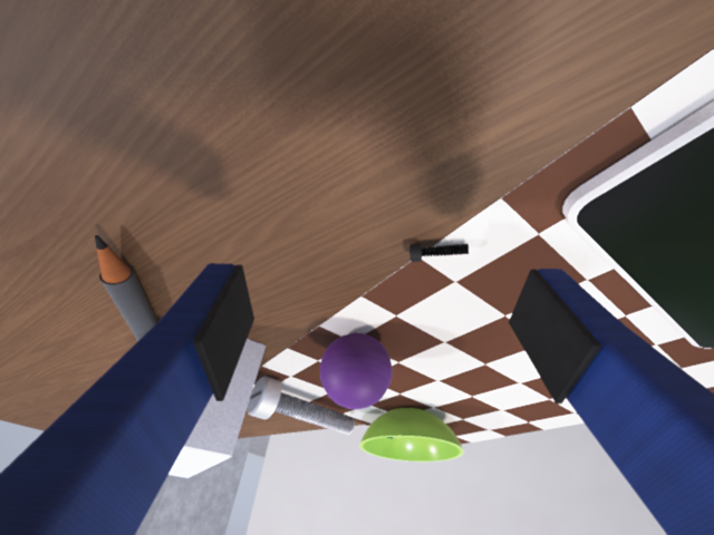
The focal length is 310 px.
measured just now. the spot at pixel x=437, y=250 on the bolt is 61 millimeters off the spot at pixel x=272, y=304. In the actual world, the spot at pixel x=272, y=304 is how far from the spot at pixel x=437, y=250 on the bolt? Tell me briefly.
61 millimeters, as you mentioned.

